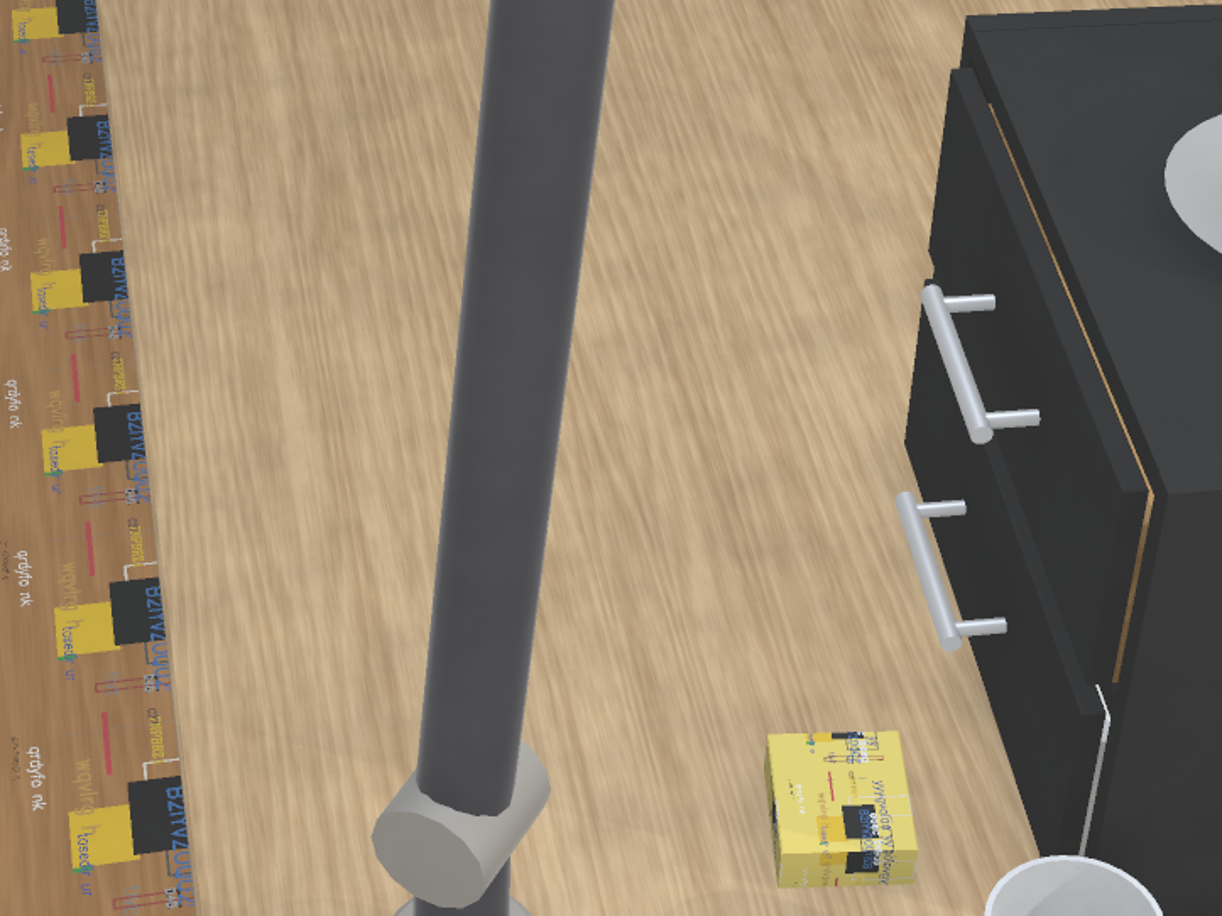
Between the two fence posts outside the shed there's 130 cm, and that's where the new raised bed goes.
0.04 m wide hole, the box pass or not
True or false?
False
